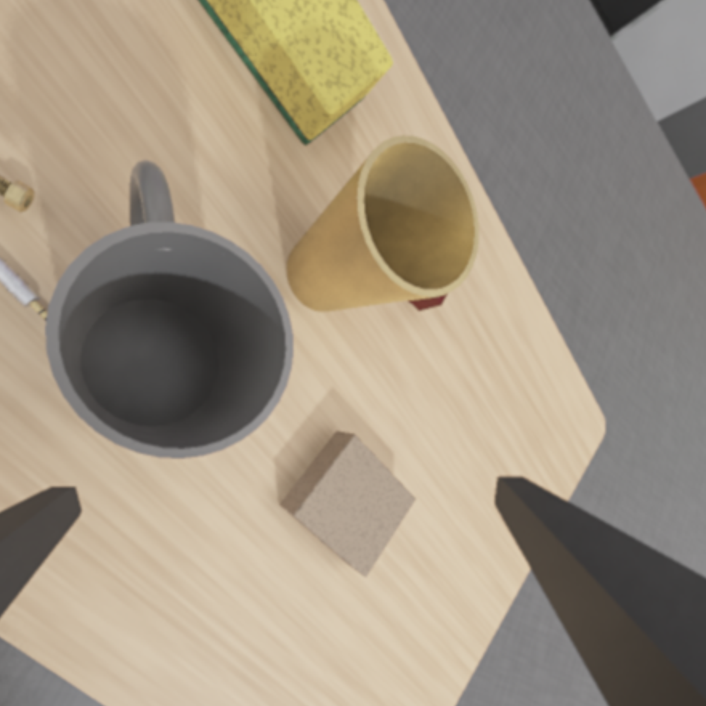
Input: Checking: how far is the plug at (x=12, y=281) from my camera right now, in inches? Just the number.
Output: 6.6
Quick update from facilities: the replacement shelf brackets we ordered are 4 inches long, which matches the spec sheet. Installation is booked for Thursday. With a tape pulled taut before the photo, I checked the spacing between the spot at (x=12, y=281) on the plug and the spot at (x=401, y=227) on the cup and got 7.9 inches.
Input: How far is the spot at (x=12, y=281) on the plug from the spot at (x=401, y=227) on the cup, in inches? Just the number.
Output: 7.9
